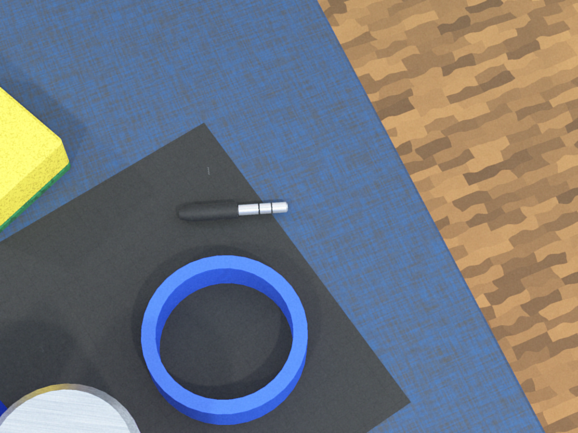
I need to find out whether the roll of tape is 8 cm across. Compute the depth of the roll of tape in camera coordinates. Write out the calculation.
Real size ≈ 9.1 cm
Edge pixels: (141, 340), (307, 340)
Apparent size = 307 - 141 = 166 px
Focal length ≈ 1140 px
Depth = focal length × real size / apparent size = 1140 × 9.1 / 166 = 62.5 cm
